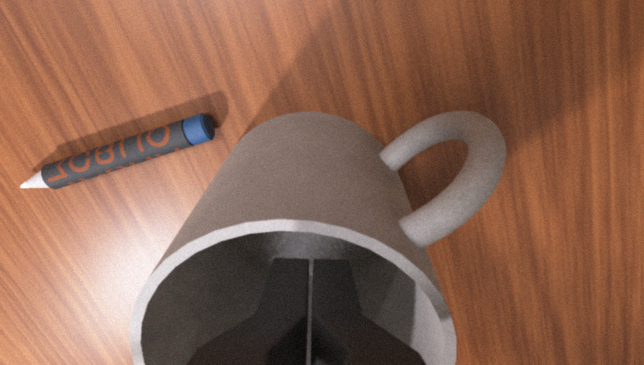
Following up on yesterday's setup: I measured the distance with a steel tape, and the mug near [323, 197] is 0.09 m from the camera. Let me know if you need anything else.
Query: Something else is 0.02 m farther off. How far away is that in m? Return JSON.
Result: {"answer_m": 0.11}
